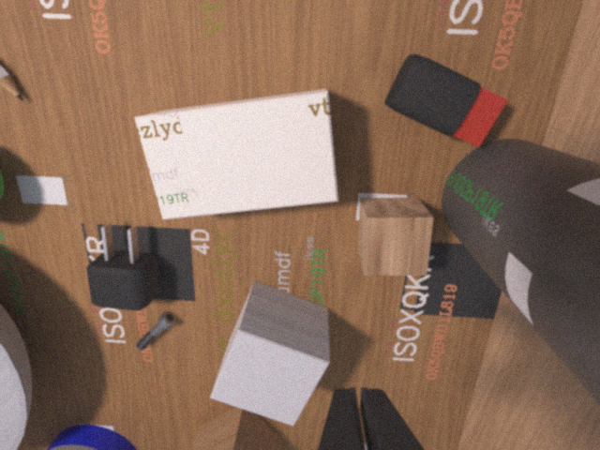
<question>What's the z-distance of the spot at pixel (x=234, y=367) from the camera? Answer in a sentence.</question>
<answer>The spot at pixel (x=234, y=367) is at a depth of 17 cm.</answer>
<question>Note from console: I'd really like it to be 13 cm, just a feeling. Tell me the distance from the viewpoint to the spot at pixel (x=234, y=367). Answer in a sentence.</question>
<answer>The z-distance from the camera to the spot at pixel (x=234, y=367) is 17 cm.</answer>
